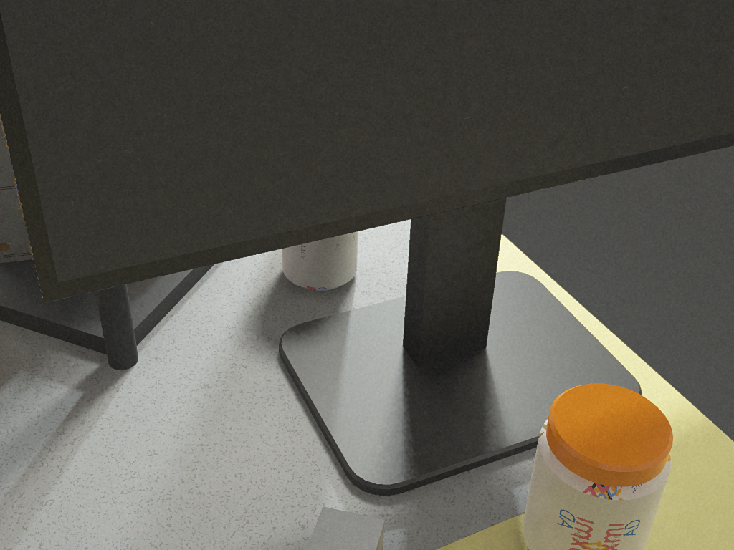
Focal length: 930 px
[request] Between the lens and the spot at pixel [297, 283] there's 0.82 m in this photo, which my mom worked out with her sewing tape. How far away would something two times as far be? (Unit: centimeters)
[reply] 164 cm.
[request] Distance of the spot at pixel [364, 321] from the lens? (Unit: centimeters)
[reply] 77.5 cm.
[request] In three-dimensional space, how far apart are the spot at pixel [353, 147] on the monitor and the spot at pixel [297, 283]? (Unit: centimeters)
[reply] 26.7 cm.
